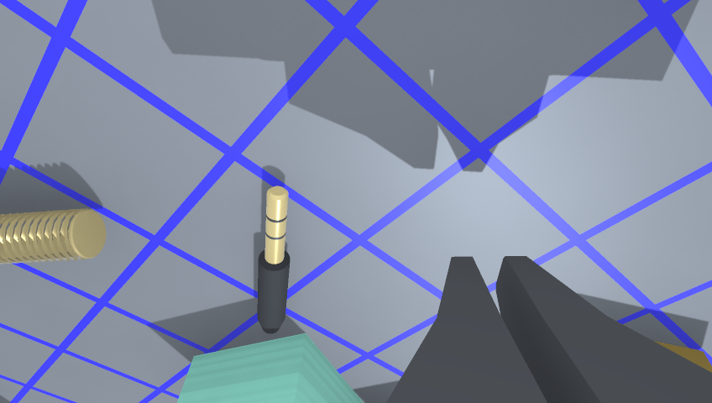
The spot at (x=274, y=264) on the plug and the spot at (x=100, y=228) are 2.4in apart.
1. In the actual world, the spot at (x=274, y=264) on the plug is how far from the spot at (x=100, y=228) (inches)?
2.4in
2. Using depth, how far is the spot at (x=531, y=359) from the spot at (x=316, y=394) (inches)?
4.7in
